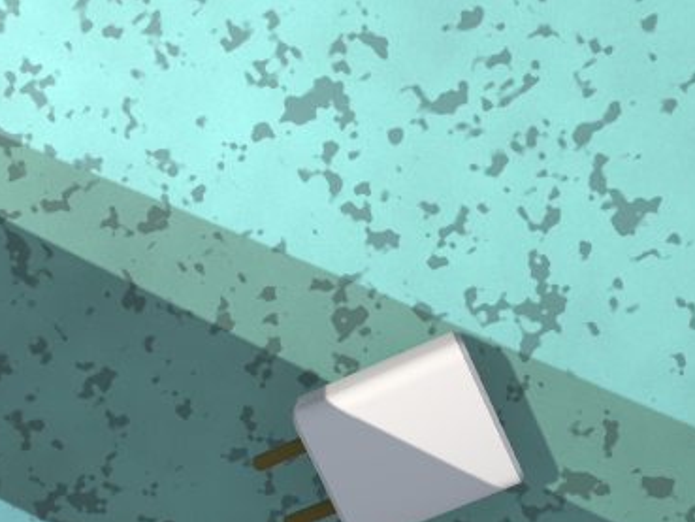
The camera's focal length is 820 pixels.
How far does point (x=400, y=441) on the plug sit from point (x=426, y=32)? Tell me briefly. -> 0.103 m
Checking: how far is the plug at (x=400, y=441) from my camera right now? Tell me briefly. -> Roughly 0.209 m.
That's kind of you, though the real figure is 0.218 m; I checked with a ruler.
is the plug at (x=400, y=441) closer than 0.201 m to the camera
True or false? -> false
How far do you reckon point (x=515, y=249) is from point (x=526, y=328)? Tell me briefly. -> I get 0.022 m.
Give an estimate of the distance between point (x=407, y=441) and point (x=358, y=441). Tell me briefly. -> Straight line: 0.013 m.
